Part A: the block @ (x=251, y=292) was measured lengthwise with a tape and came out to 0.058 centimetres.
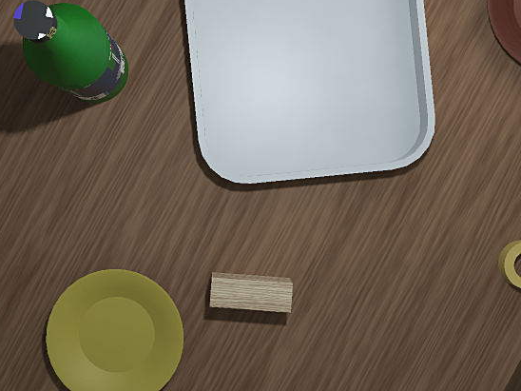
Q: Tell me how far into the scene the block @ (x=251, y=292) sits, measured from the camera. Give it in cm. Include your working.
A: 0.058 centimetres can't be right, so I'll go by the picture.
True span ≈ 8.8 cm
Endpoints: (211, 289), (291, 295)
Span in the image = sqrt((291 - 211)^2 + (295 - 289)^2) = 80 px
Focal length ≈ 760 px
Distance = focal length * true span / span in the image = 760 * 8.8 / 80 = 83.6 cm
